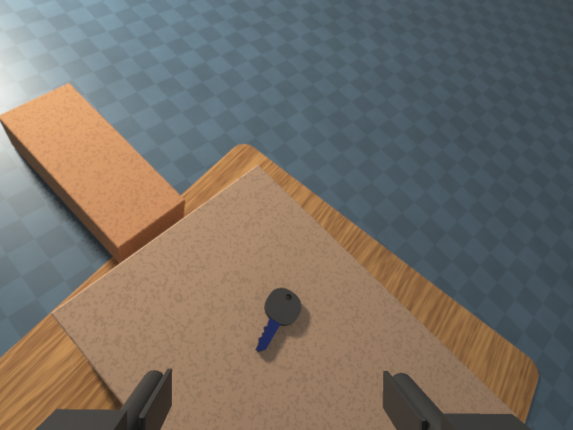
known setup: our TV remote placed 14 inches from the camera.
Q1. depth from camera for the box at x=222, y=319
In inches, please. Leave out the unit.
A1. 9.1

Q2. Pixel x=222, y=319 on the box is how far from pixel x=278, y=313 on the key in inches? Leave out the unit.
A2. 1.3

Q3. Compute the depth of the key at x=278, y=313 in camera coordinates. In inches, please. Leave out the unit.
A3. 9.4

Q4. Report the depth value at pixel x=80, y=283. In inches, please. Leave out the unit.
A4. 12.1

